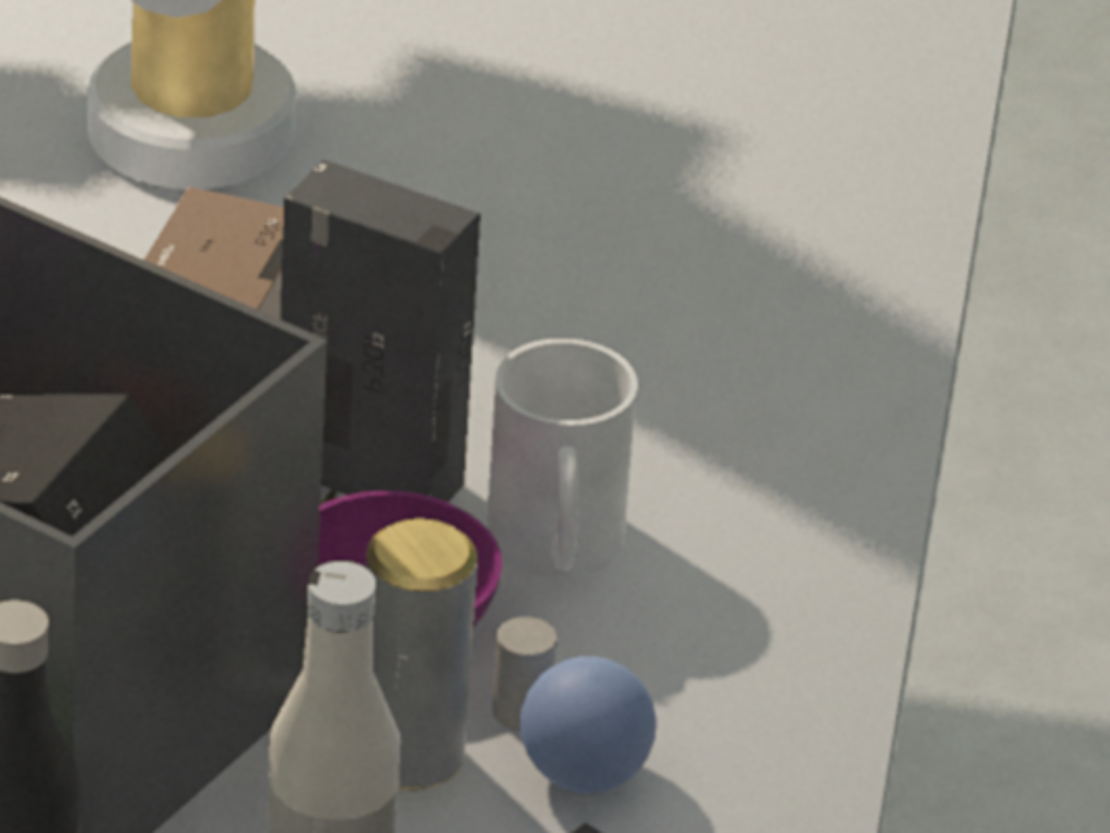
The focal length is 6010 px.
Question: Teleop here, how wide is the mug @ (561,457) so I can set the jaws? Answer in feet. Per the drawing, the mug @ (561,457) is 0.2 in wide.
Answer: Roughly 0.2ft. The 0.2 in figure must have the wrong number or unit.

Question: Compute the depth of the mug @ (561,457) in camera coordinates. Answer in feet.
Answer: 9.9ft

